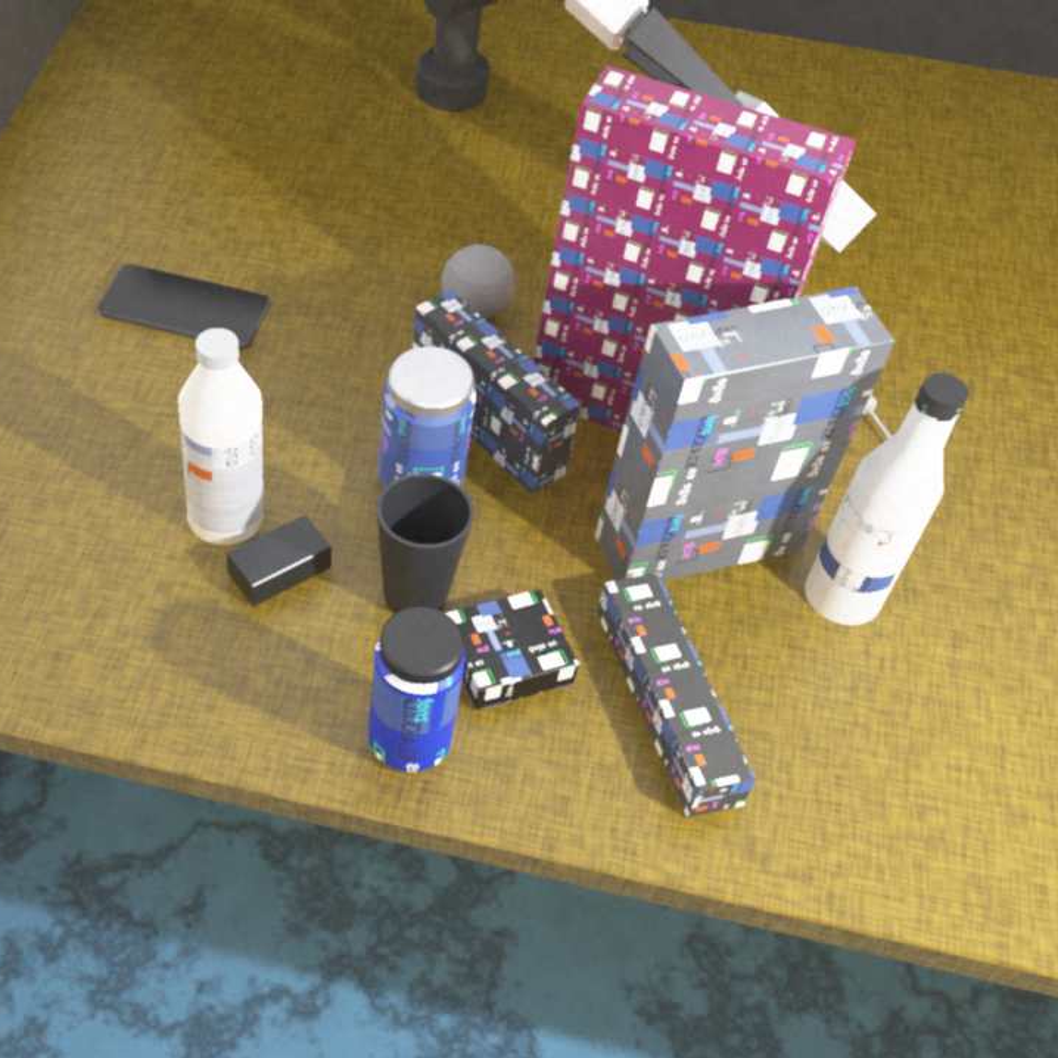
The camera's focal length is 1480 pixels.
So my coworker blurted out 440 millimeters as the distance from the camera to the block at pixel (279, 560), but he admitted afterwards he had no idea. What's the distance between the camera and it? 1154 millimeters
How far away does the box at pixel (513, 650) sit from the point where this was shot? 1107 millimeters
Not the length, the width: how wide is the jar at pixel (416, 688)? 58 millimeters
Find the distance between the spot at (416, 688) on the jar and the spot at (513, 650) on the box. 147 millimeters
